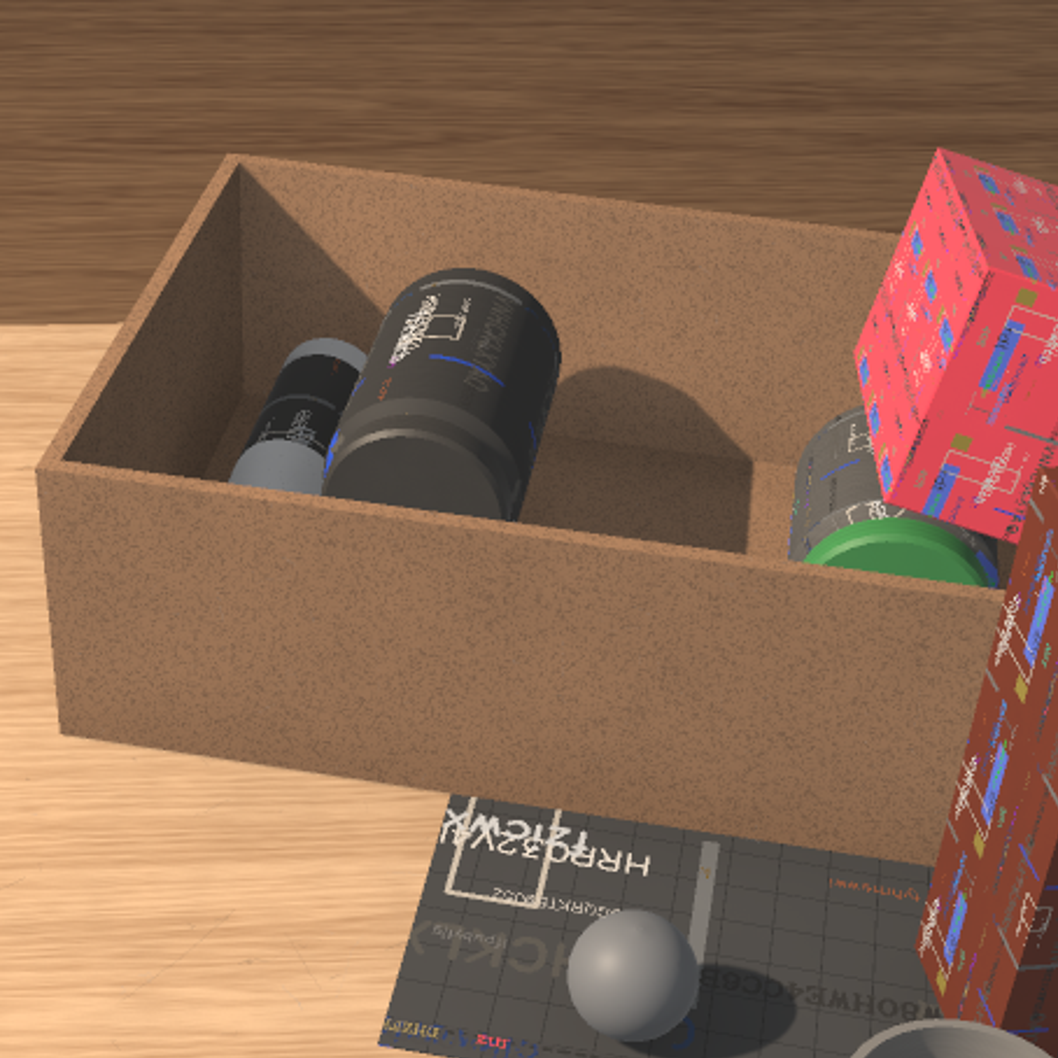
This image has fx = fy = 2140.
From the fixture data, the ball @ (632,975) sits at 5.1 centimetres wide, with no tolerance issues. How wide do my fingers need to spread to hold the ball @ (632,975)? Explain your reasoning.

True span ≈ 5.1 cm (your figure)
So the width is 5.1 cm.
